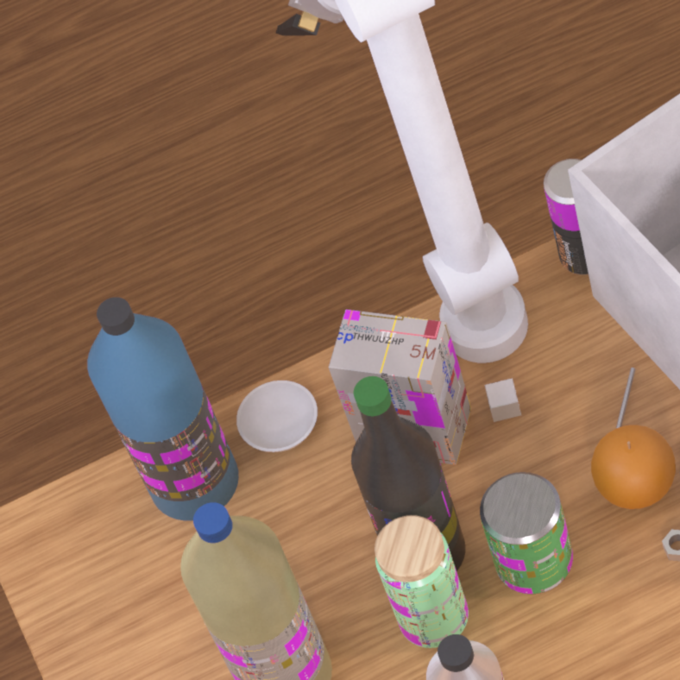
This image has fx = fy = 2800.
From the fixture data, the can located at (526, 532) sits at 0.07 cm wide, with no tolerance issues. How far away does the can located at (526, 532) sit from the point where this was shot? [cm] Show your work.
0.07 cm can't be right, so I'll go by the picture.
True size ≈ 7.3 cm
Opposite edges: (487, 542), (565, 523)
Apparent size = √((565 − 487)² + (542 − 523)²) = 80 px
Depth = focal length × true size / apparent size = 2800 × 7.3 / 80 = 255.5 cm
